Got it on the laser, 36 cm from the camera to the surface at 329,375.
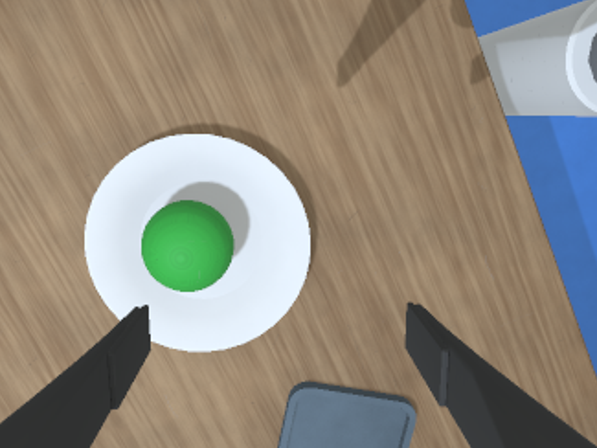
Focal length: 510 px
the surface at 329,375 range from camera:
36 cm
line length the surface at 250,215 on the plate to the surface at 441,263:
13.3 cm
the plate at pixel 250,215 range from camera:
32.8 cm
